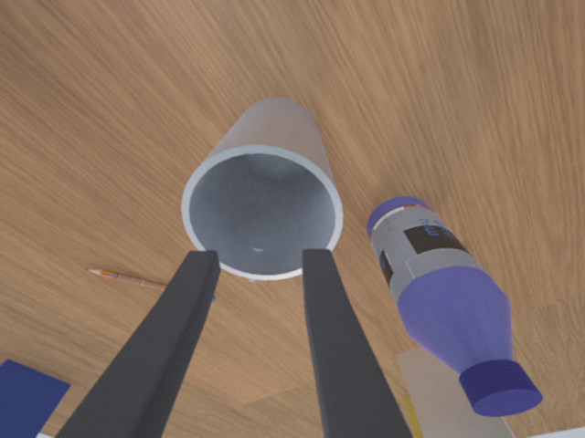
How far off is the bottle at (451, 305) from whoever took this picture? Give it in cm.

14.1 cm

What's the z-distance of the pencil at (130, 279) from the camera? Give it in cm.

28.4 cm

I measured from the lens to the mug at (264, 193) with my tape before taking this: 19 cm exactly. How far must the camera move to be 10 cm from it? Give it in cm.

9 cm

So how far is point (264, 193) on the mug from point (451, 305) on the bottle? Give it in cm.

13.5 cm

